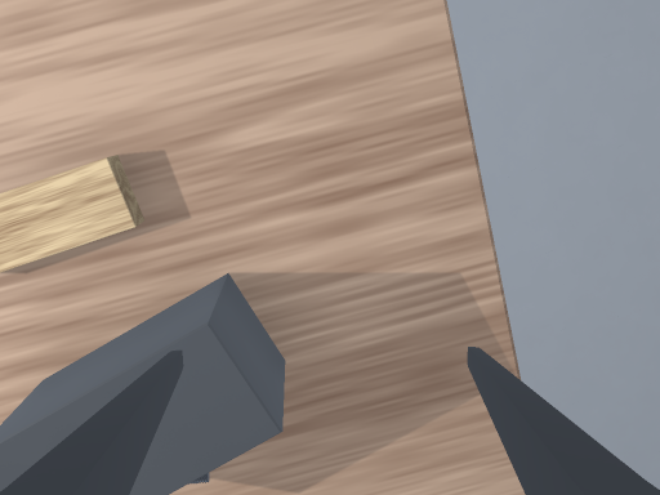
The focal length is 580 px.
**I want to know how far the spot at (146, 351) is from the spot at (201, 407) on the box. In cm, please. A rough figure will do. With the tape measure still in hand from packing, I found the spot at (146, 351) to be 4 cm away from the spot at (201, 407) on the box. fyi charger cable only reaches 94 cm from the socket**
4 cm

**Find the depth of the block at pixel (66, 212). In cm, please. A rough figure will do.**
~33 cm

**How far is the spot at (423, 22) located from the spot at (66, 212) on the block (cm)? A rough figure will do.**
~23 cm

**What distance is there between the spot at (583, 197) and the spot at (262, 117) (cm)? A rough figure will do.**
~115 cm

